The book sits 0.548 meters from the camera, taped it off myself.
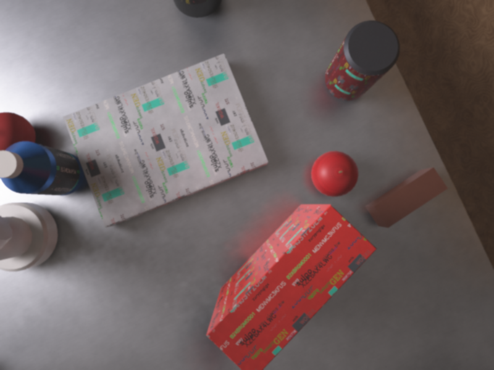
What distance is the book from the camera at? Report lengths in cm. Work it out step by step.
Depth ≈ 54.8 cm, as given
There's nothing to calculate: the depth is 54.8 cm.
